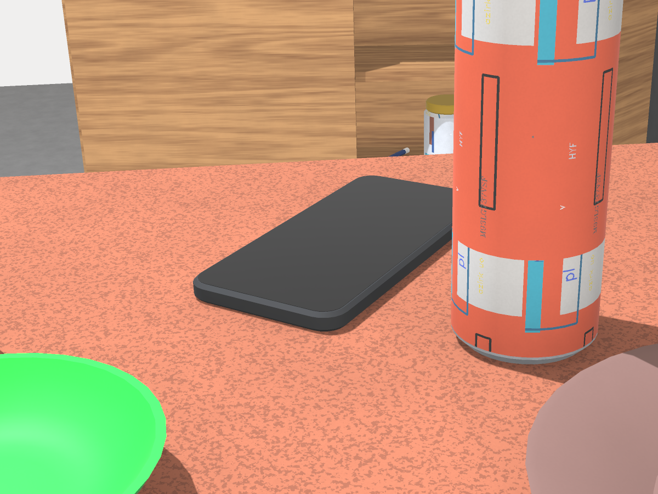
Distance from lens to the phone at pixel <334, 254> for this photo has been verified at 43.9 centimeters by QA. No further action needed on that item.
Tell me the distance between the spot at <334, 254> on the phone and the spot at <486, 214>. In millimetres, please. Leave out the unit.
106
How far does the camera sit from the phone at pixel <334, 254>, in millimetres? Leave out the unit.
439
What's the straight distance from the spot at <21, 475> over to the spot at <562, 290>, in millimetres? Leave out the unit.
182
